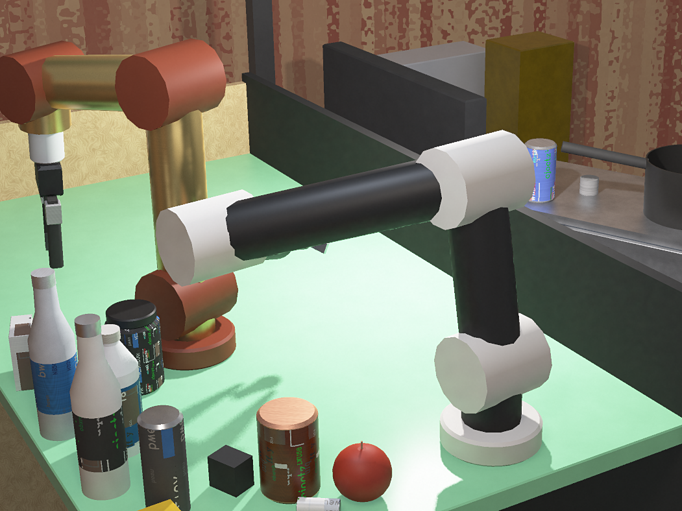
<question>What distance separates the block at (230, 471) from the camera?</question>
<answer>about 150 centimeters</answer>
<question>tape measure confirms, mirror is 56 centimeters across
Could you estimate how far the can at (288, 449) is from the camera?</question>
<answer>about 146 centimeters</answer>
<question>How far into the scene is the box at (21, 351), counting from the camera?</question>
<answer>about 174 centimeters</answer>
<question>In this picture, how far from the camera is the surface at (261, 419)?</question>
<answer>about 147 centimeters</answer>
